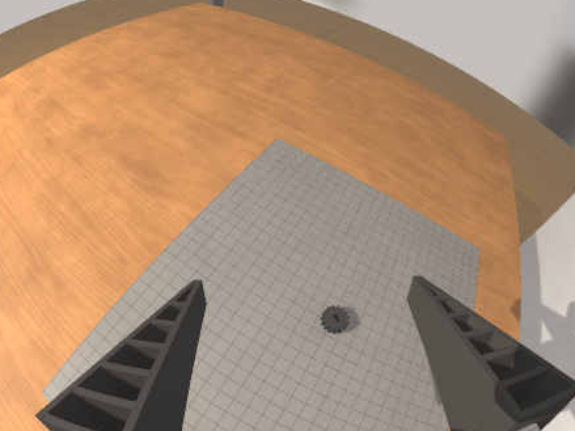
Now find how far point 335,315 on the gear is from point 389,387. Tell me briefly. Roughly 3.2 inches.
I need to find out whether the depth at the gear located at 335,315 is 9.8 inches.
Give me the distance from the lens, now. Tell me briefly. 9.7 inches or so.
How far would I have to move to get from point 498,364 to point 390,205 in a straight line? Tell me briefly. Approximately 11.6 inches.
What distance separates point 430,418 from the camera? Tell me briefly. The depth is 8 inches.
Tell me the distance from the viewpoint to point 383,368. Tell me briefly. Approximately 9 inches.
